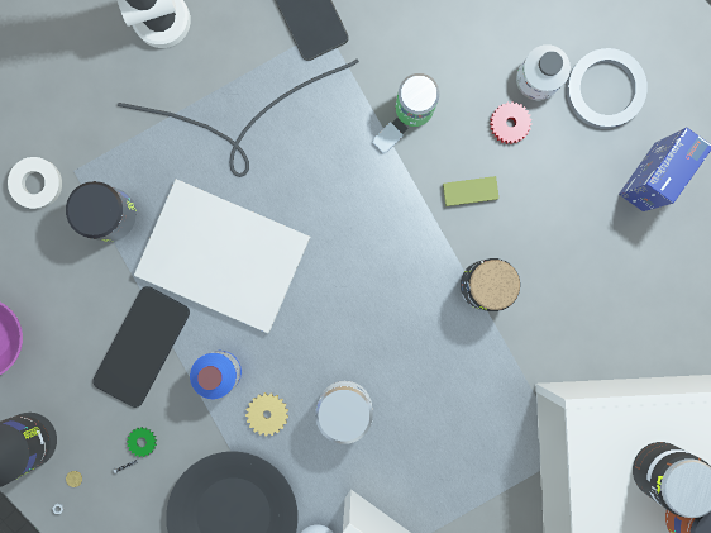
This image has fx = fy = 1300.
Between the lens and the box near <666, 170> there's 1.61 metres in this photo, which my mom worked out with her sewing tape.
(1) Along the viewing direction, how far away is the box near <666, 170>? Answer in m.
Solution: 1.61
